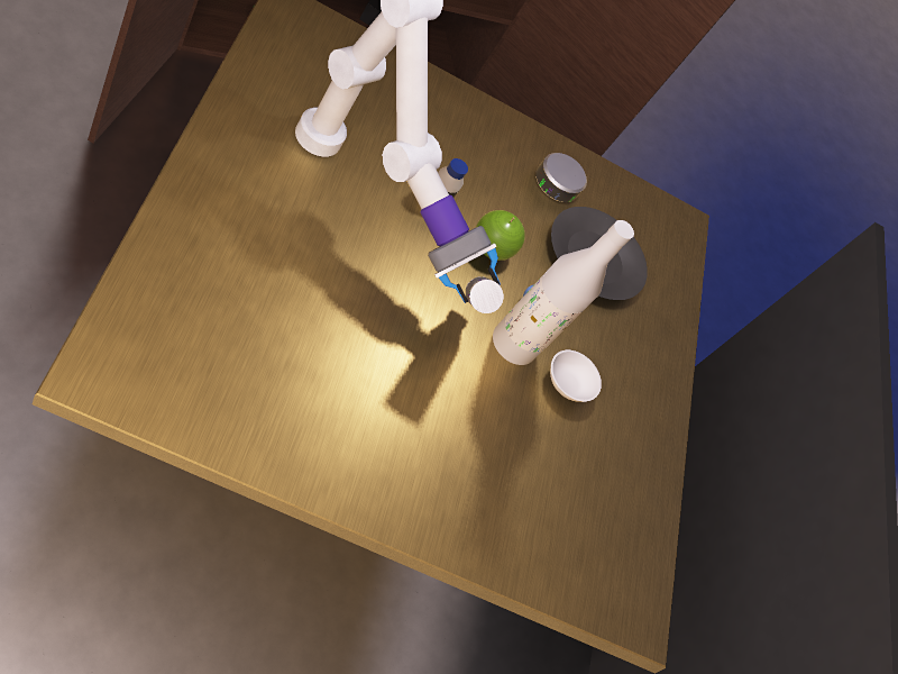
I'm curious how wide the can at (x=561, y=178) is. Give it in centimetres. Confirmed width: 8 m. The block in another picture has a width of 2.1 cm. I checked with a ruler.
8 m can't be right. It looks like about 8 cm.
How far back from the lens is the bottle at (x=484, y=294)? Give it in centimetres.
roughly 150 cm
